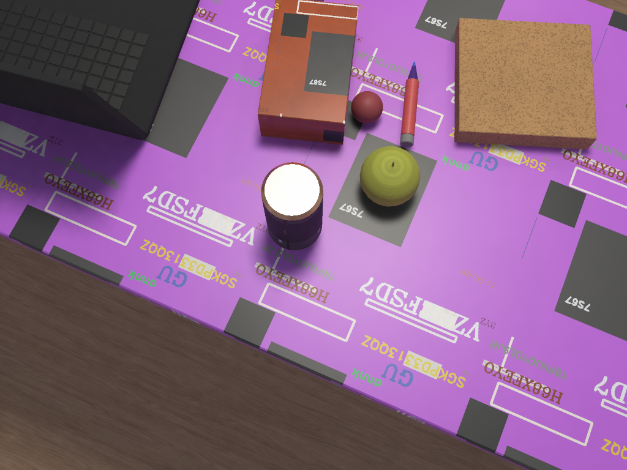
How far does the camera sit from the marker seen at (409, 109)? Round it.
~93 cm.
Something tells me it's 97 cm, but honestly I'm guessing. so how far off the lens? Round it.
~93 cm.
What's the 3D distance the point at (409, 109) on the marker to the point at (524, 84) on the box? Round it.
~14 cm.
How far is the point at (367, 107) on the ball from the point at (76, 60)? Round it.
~38 cm.
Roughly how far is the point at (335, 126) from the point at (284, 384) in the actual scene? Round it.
~102 cm.
